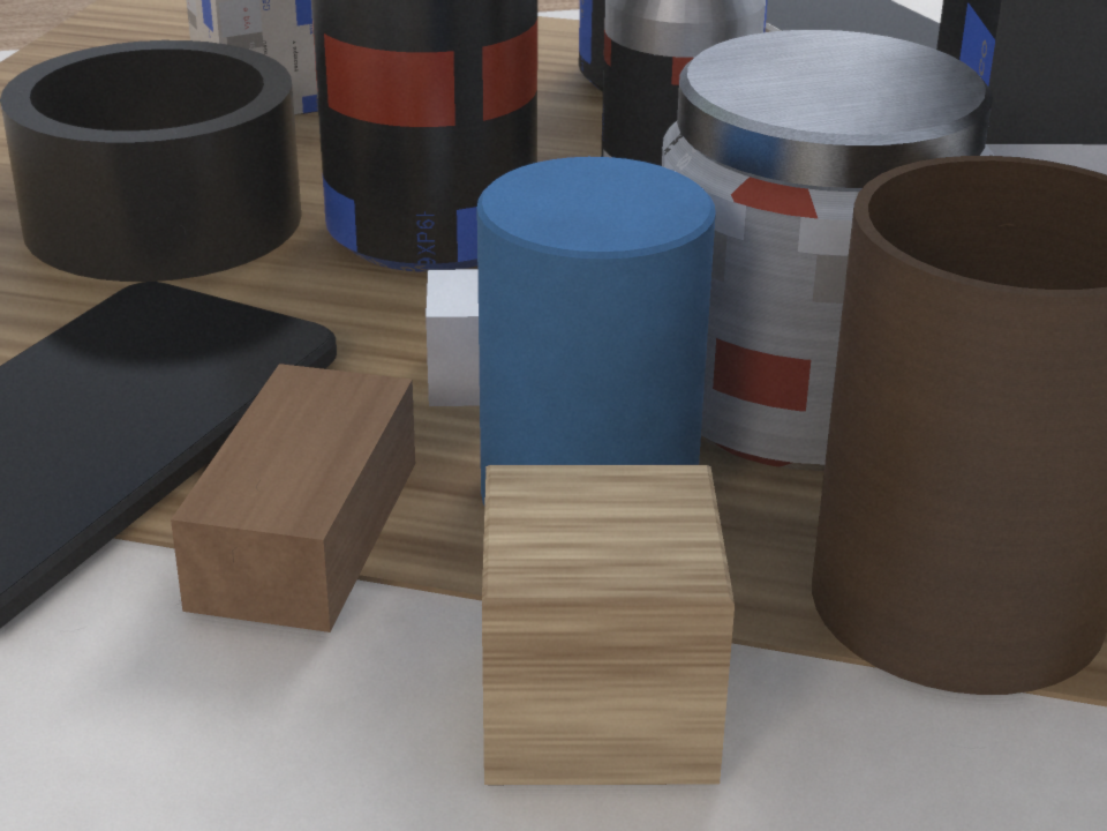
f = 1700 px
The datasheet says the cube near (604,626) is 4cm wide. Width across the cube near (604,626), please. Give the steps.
Actual span ≈ 4.0 cm (from the question)
Answer: 4.0 cm
